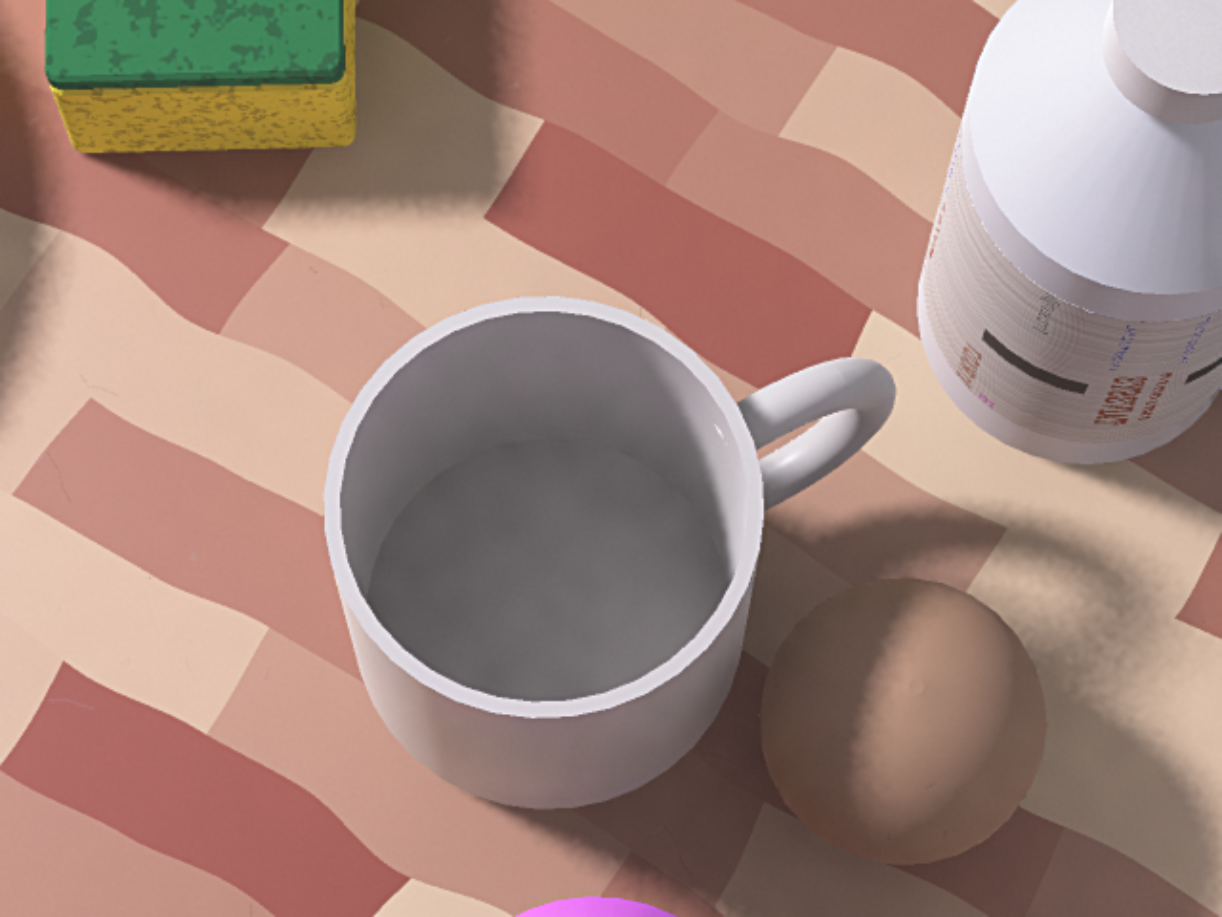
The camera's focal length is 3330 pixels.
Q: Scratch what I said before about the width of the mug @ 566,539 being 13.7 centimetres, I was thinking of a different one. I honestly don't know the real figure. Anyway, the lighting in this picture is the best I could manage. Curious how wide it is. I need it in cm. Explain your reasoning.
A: Depth: about 62.7 cm
Endpoints: (357, 395), (746, 620)
Size in the image = sqrt((746 - 357)^2 + (620 - 395)^2) = 449 px
Actual size = depth * size in the image / focal length = 62.7 * 449 / 3330 = 8.5 cm
